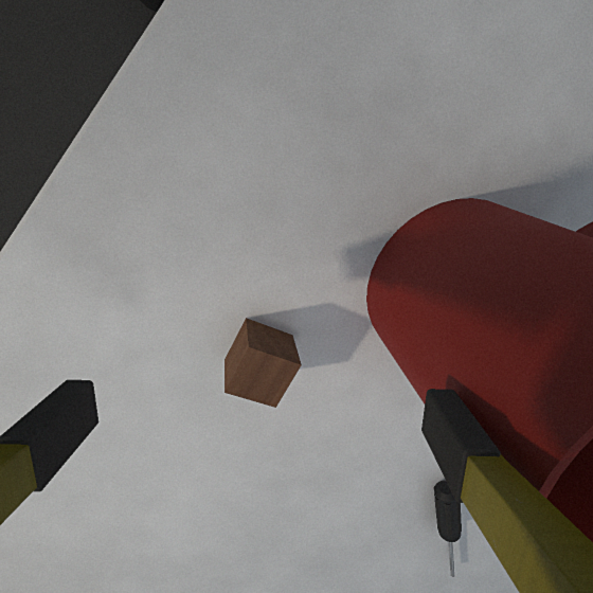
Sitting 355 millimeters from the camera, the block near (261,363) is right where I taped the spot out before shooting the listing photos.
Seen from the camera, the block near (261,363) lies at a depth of 355 millimeters.
